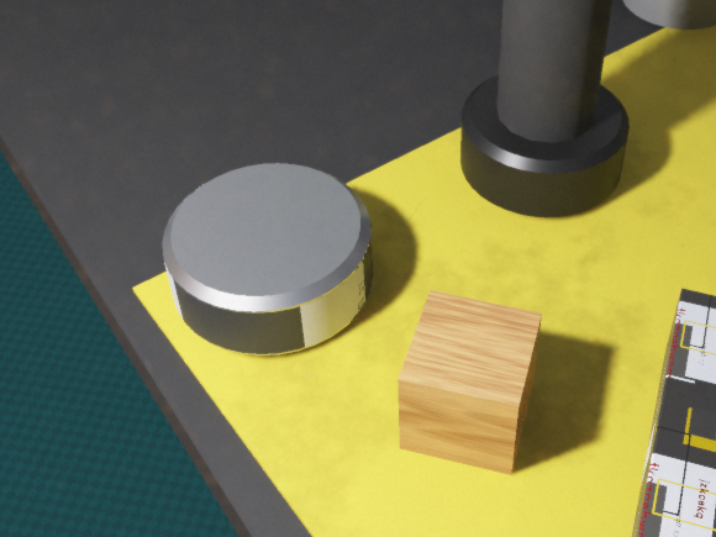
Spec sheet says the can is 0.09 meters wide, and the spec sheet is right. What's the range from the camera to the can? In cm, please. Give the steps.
True size ≈ 9.0 cm, as given
Edge pixels: (167, 269), (371, 249)
Size in pixels = √((371 − 167)² + (269 − 249)²) = 205 px
Focal length ≈ 1010 px
Depth = focal length × true size / size in pixels = 1010 × 9.0 / 205 = 44.3 cm
